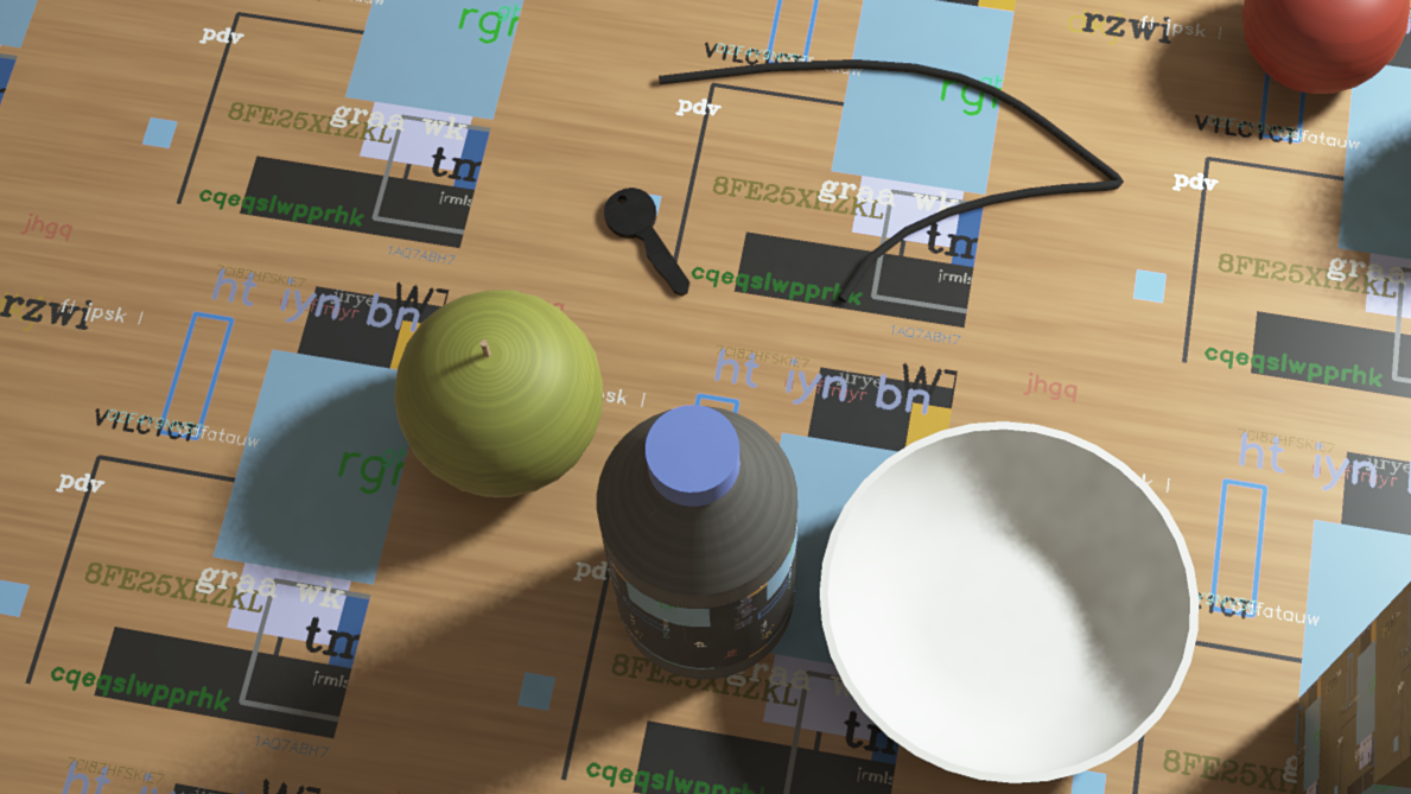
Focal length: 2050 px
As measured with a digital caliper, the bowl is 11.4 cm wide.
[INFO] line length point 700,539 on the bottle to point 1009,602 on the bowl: 13.9 cm.
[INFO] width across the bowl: 11.4 cm.
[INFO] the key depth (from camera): 70.4 cm.
